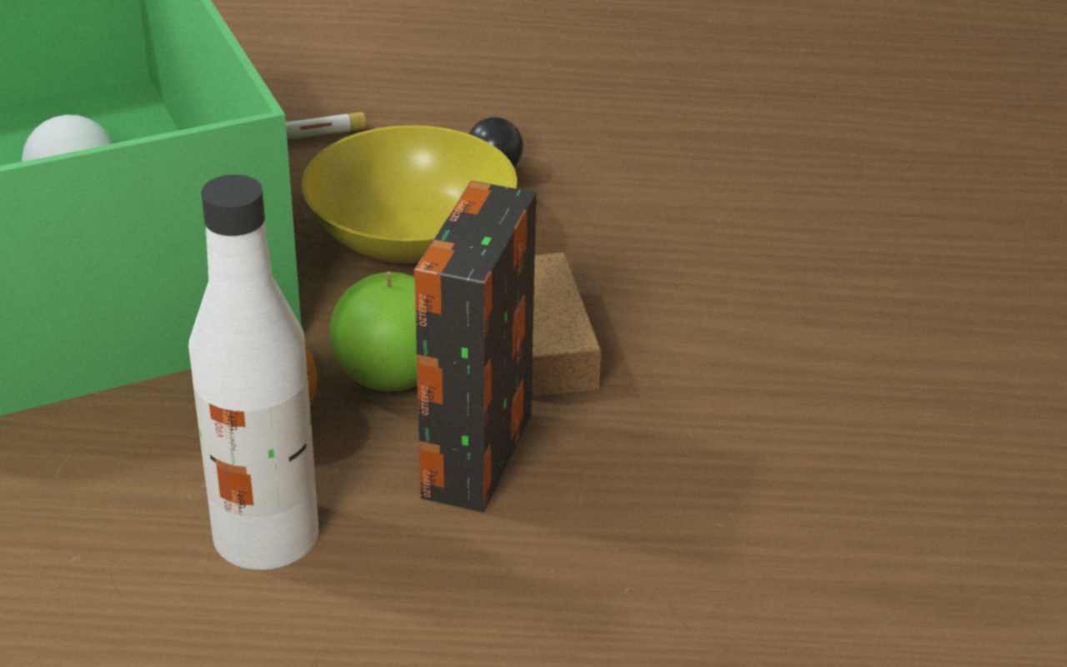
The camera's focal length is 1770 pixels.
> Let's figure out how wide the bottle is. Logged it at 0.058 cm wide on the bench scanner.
About 0.058 m, going by the photo. Is 0.058 cm a typo?
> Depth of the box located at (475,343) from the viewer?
0.953 m.
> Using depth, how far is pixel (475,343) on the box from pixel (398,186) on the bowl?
0.357 m.
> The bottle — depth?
0.91 m.
